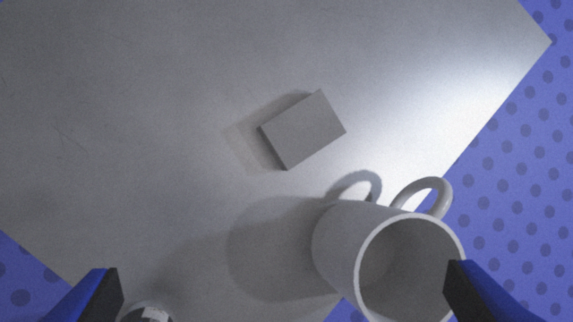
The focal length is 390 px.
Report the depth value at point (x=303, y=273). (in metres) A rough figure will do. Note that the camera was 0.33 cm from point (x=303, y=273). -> About 0.33 meters, going by the photo. Is 0.33 cm a typo?
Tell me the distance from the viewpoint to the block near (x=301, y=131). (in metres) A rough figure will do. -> It's about 0.3 meters away.
